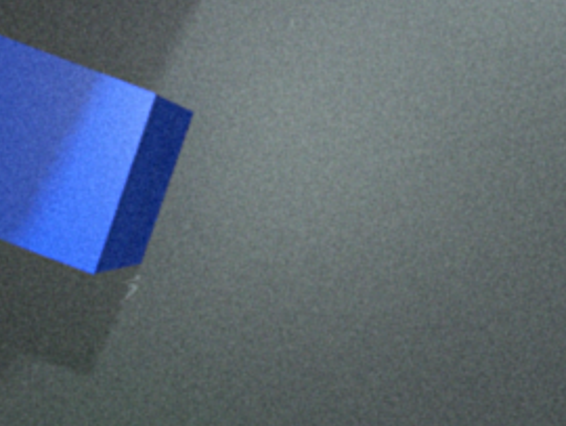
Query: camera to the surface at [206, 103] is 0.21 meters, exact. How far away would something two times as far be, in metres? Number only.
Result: 0.42
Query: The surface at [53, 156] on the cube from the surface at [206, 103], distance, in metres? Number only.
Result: 0.04
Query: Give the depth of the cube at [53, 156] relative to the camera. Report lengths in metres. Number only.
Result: 0.18
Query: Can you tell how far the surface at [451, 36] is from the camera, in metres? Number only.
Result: 0.204
